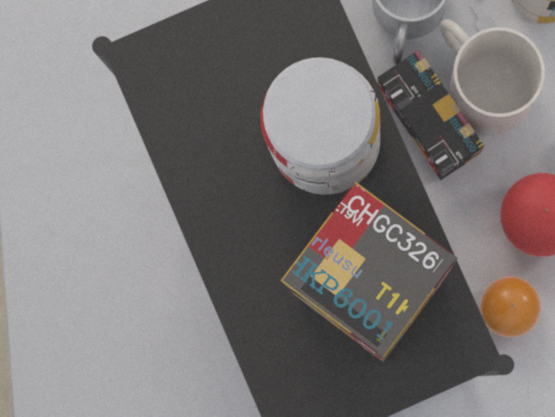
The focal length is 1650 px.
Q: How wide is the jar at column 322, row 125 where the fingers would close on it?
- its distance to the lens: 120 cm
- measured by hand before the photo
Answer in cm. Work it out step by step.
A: Depth = 120.0 cm (given)
Opposite edges: (261, 125), (380, 125)
Apparent span = 380 - 261 = 119 px
Real span = depth × apparent span / focal length = 120.0 × 119 / 1650 = 8.7 cm
